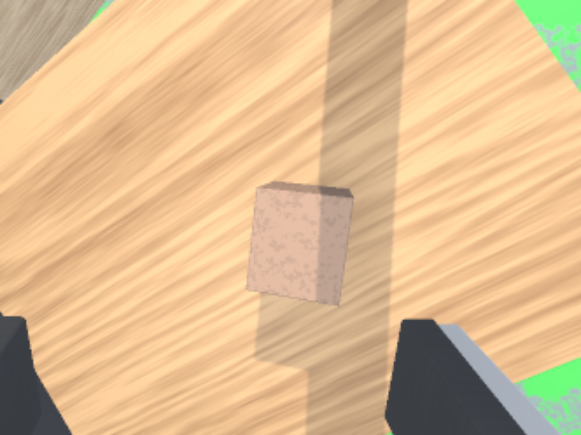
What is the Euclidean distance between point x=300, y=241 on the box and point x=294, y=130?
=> about 4.4in
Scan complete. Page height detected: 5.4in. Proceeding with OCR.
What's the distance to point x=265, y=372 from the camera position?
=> about 14.6in
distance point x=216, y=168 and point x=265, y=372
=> about 6.9in
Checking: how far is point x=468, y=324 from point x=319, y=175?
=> about 5.9in
